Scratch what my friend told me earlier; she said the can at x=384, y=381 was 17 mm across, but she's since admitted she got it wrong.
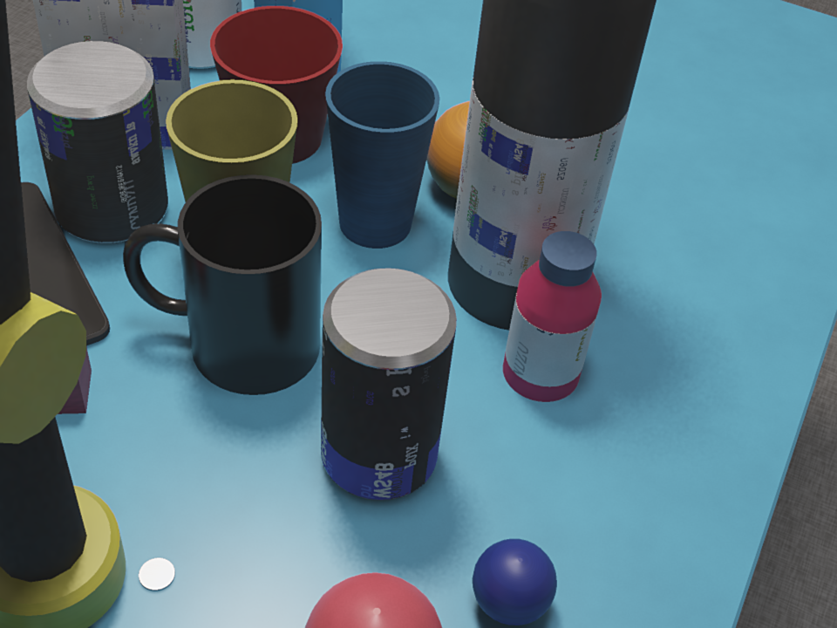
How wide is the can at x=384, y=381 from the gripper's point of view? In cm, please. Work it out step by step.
Distance ≈ 58.9 cm
Edges: (321, 382), (447, 386)
Apparent size = √((447 − 321)² + (386 − 382)²) = 126 px
Focal length ≈ 1170 px
True size = distance × apparent size ÷ focal length = 58.9 × 126 ÷ 1170 = 6.3 cm
